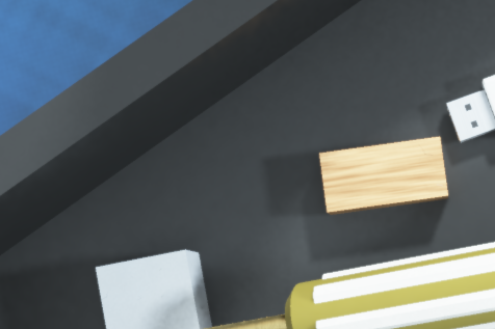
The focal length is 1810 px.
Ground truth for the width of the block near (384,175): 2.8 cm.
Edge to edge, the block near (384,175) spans 2.8 cm.
